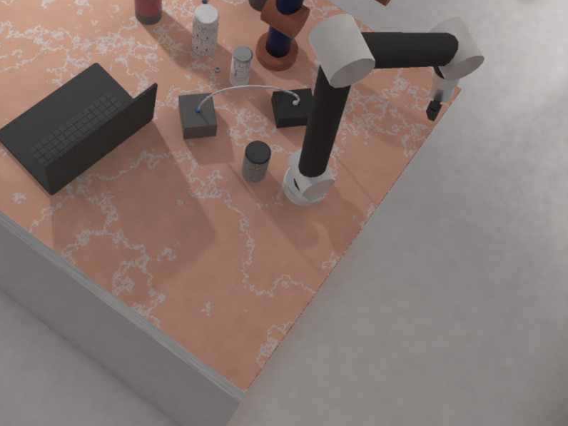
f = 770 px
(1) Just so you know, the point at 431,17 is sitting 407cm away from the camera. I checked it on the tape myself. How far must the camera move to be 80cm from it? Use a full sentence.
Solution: That comes to 327cm.
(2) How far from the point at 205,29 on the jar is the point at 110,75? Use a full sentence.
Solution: Between the point at 205,29 on the jar and the point at 110,75, the distance is 37cm.
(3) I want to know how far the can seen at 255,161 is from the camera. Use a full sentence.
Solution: Seen from the camera, the can seen at 255,161 lies at a depth of 248cm.
